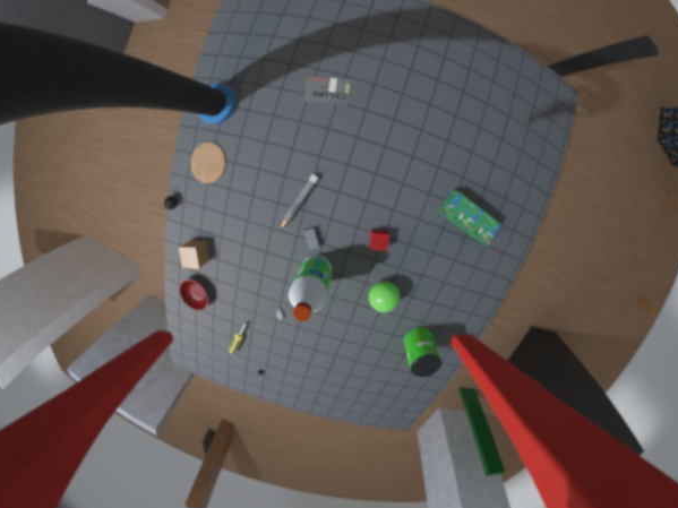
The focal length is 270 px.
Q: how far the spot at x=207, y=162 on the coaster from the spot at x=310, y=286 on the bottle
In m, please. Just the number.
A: 0.357
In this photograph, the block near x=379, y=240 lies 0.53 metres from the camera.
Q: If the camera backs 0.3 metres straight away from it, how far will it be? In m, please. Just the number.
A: 0.83
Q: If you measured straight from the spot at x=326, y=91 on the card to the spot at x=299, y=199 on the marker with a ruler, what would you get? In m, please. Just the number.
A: 0.229
